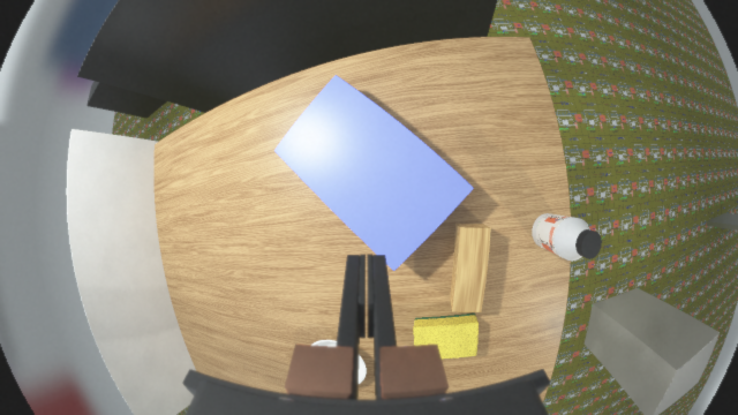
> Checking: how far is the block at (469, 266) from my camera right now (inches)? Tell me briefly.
About 11 inches.
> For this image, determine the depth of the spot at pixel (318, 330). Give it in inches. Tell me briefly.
Close to 15.3 inches.
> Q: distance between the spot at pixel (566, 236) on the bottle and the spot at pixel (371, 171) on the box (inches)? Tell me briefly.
Just about 9.7 inches.
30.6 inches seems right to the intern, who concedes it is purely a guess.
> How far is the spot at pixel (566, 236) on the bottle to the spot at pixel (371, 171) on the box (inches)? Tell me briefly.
roughly 9.7 inches
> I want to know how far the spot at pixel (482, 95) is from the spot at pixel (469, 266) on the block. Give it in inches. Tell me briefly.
I get 9.6 inches.
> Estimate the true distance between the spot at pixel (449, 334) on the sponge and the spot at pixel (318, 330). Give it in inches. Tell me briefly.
Roughly 8.8 inches in a straight line.
